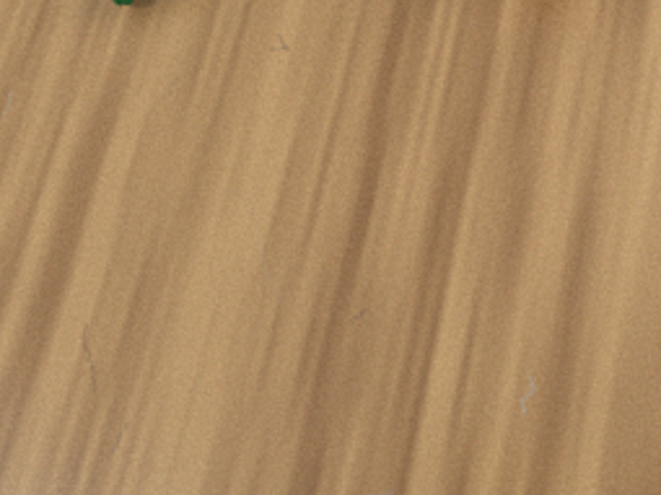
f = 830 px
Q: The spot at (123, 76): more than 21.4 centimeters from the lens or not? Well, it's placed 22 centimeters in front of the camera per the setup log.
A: yep
